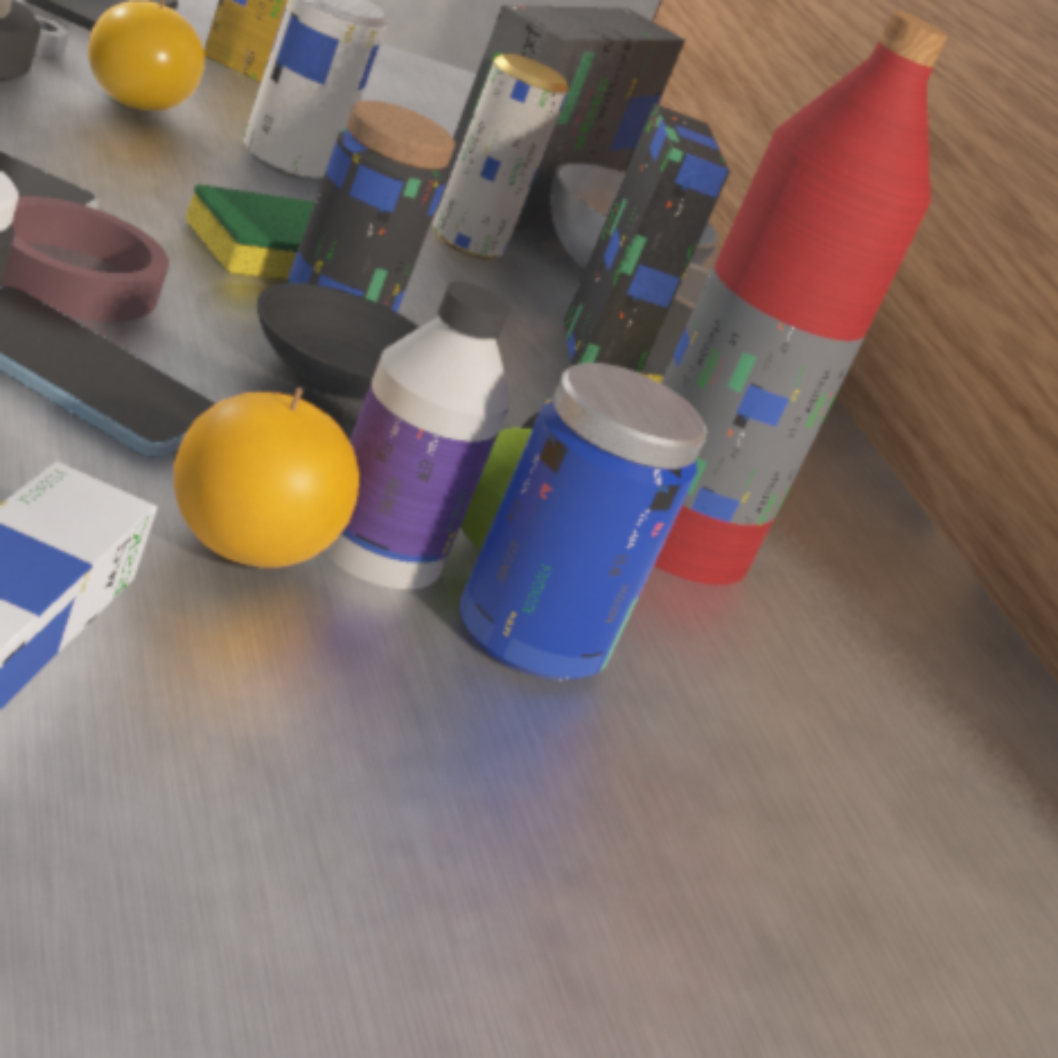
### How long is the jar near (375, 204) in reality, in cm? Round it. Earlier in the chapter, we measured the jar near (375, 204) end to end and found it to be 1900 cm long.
That 1900 cm doesn't fit this picture. I'd estimate 11 cm.

